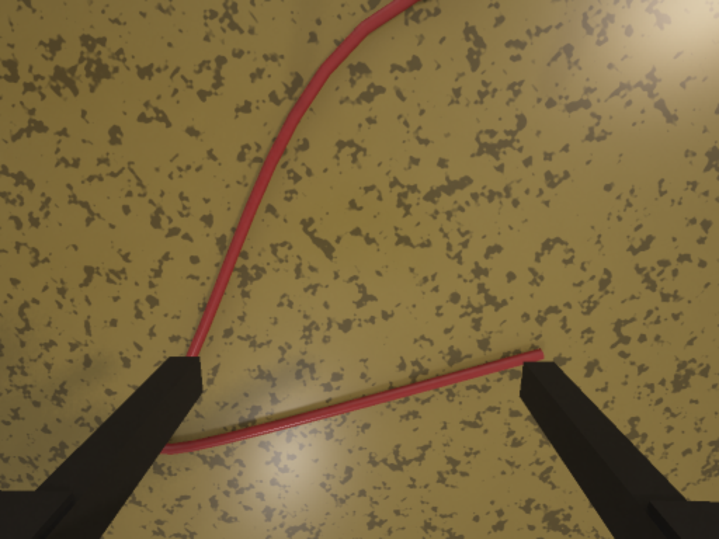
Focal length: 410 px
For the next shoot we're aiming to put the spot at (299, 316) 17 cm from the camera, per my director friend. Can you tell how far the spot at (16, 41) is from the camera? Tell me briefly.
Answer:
Roughly 20.7 cm from the viewpoint.
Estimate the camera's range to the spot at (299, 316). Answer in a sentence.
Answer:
It's 24 cm away.
